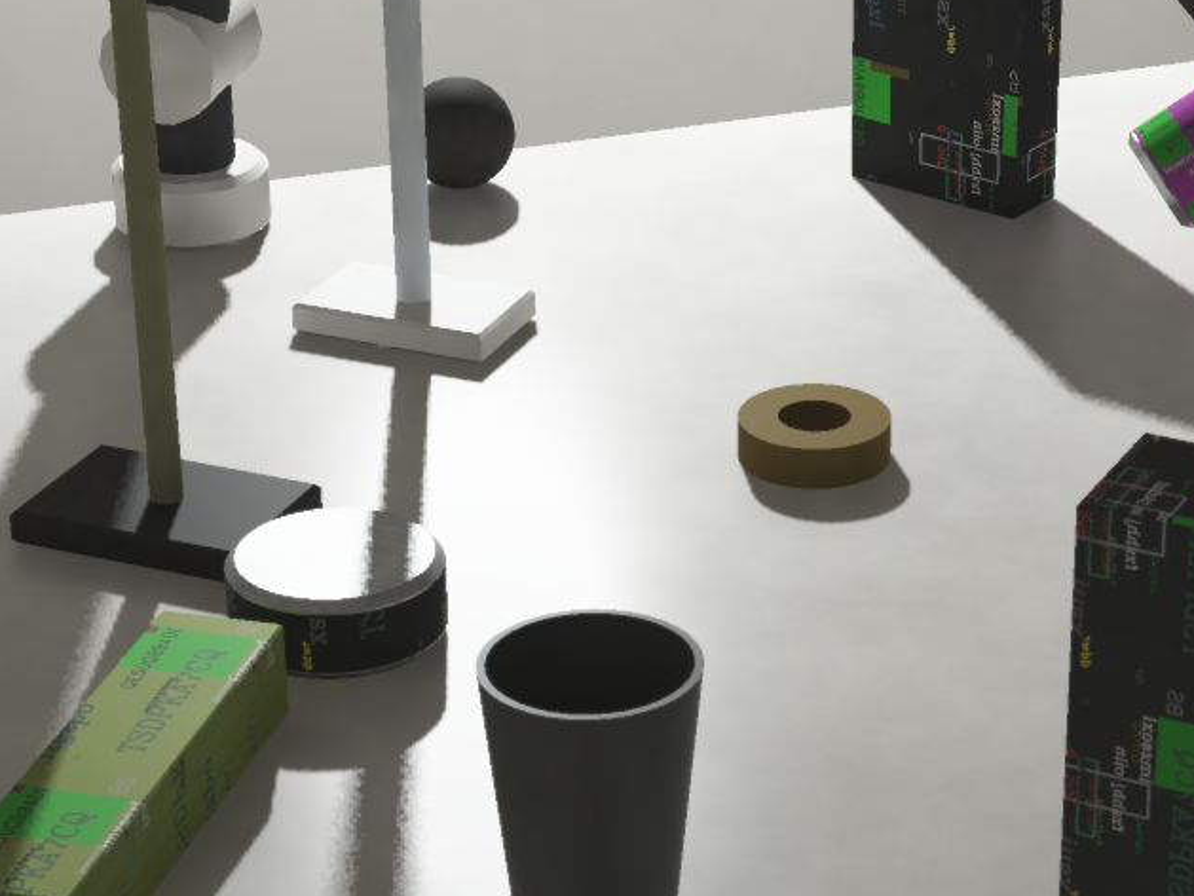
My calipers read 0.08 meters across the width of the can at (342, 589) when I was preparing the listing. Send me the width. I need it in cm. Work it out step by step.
True size: about 8.0 cm (from the question)
So the width is 8.0 cm.
